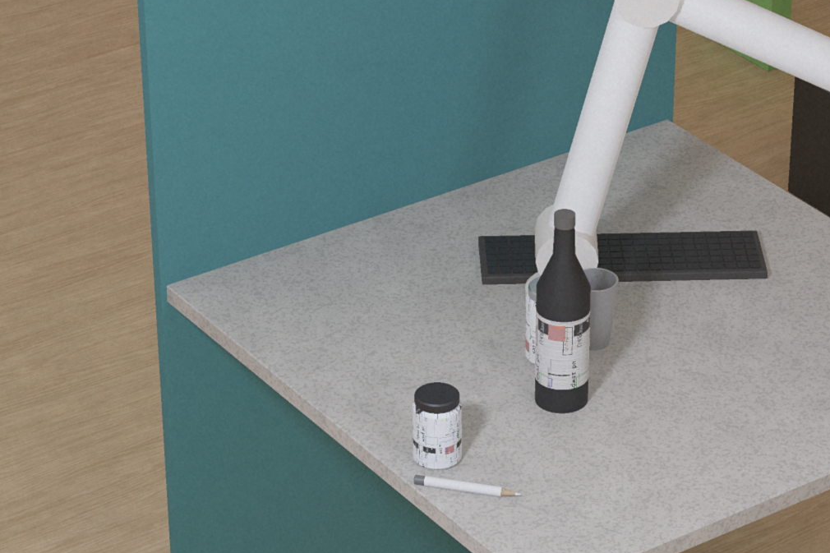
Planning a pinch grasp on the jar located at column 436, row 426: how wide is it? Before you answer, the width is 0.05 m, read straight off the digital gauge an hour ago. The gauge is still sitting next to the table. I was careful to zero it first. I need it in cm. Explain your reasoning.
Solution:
Physical span ≈ 5.0 cm, as given
Answer: 5.0 cm
